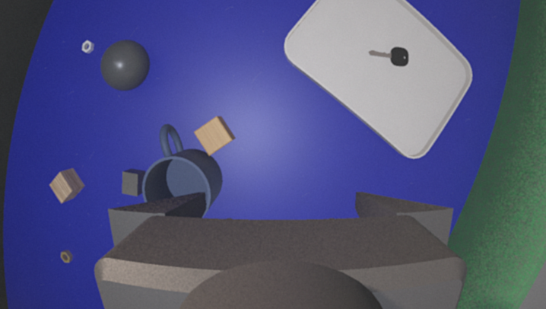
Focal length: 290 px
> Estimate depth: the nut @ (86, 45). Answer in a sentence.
Its depth is about 35.7 cm.
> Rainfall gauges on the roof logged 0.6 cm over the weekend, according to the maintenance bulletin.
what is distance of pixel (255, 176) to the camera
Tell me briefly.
Depth: 38.5 cm.
